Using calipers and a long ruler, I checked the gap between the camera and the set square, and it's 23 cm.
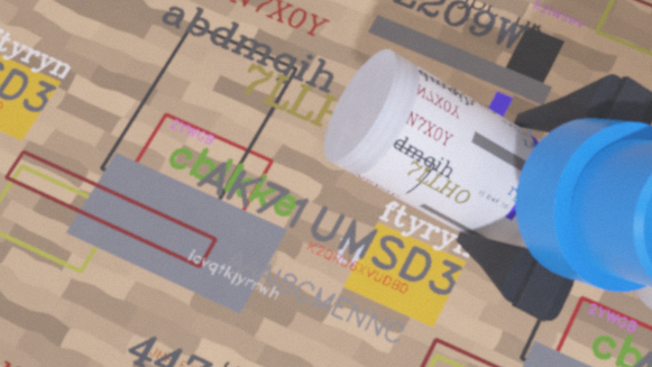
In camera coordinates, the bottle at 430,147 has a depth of 67 cm.
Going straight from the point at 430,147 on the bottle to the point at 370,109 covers 4 cm.
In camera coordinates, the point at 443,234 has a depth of 92 cm.
